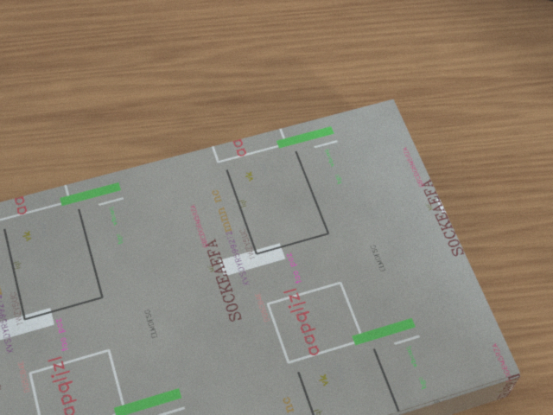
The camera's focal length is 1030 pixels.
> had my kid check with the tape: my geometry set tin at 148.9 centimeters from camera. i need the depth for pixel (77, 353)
38.6 centimeters
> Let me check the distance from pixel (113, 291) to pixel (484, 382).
14.5 centimeters
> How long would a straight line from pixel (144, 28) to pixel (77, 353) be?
17.6 centimeters
